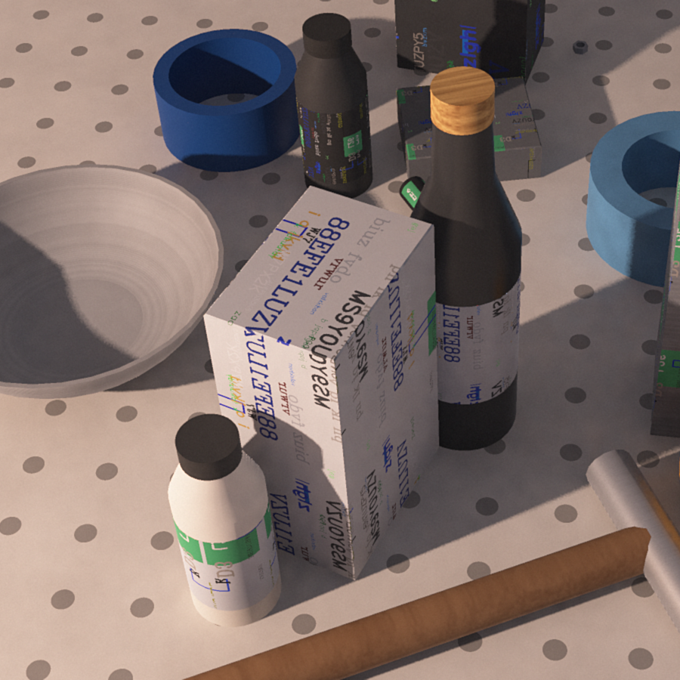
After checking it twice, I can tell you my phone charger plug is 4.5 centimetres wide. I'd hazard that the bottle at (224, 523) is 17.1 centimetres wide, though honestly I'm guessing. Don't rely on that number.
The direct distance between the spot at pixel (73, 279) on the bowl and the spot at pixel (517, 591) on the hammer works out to 36.7 centimetres.
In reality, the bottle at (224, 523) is 4.6 centimetres wide.
